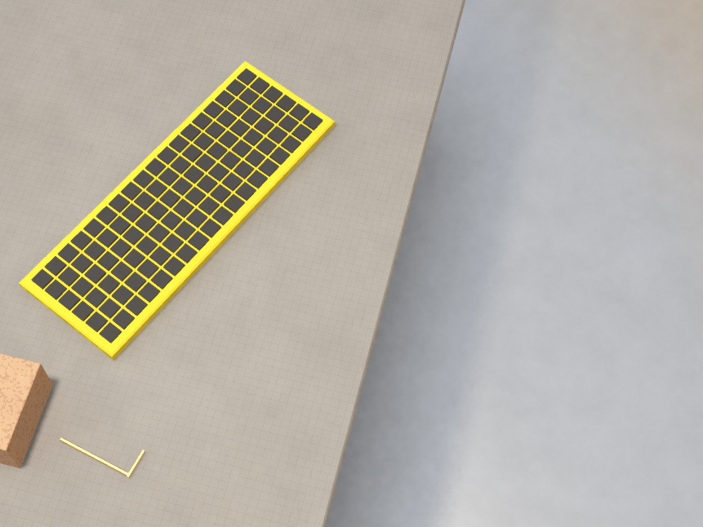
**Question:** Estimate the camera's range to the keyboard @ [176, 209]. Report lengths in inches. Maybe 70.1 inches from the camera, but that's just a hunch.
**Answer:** 47.5 inches

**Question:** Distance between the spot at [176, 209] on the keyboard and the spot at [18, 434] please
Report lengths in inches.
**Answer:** 11.3 inches

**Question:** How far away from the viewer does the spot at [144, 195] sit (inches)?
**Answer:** 47.8 inches

